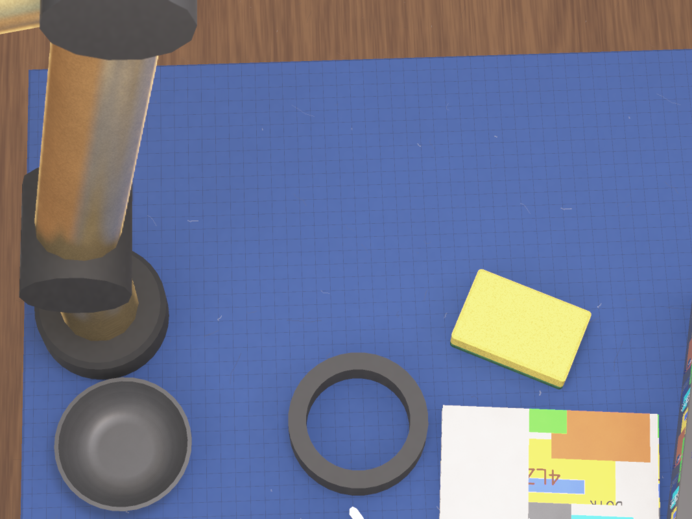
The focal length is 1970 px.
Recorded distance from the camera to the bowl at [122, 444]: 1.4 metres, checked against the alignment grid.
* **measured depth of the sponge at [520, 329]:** 1.4 metres.
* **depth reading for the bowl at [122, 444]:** 1.4 metres.
